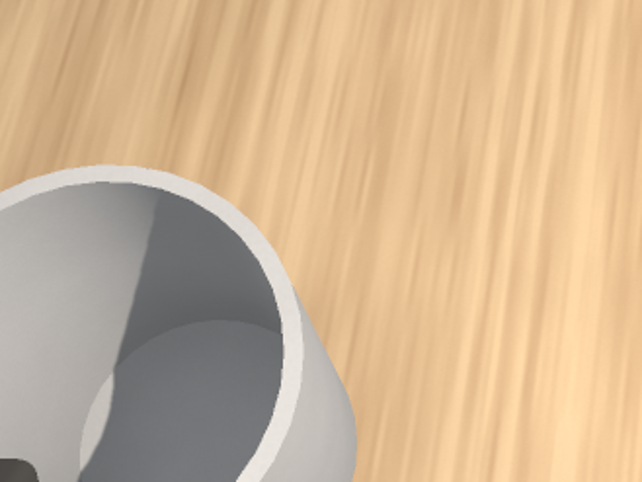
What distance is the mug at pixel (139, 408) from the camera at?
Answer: 8.7 inches, roughly.
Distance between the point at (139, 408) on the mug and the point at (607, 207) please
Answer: Approximately 4.9 inches.
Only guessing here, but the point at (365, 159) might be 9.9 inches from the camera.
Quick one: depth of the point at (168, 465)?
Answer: Depth: 8.5 inches.
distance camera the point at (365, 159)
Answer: Approximately 9.6 inches.
